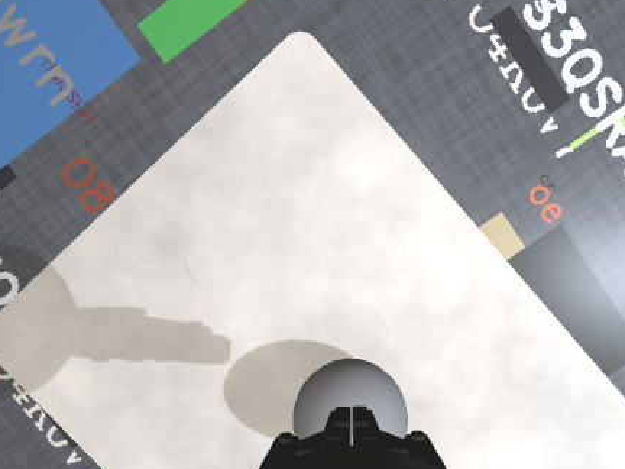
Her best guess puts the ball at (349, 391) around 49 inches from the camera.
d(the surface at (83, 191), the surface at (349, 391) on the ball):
7 inches
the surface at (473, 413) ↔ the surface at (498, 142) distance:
5.9 inches
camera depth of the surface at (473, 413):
8.7 inches
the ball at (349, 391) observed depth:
7.1 inches
